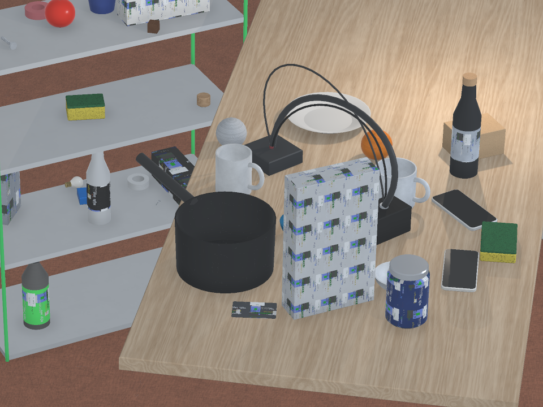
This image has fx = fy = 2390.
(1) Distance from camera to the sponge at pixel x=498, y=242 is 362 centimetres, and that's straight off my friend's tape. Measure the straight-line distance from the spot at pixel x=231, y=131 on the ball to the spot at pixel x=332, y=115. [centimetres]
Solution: 21 centimetres
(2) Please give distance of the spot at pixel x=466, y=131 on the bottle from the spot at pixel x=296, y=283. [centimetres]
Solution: Straight line: 49 centimetres.
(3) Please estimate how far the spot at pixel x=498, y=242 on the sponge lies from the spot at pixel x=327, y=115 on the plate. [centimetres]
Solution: Straight line: 49 centimetres.
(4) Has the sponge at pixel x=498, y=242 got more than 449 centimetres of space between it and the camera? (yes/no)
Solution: No.
